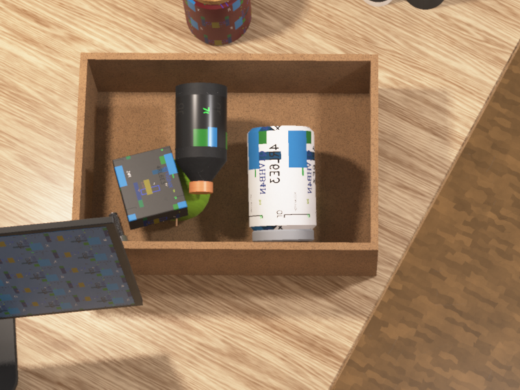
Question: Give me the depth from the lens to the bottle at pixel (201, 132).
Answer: 250 cm

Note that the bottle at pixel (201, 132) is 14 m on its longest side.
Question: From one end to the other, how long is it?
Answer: That 14 m doesn't fit this picture. I'd estimate 14 cm.

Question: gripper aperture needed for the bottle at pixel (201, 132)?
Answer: 6 cm

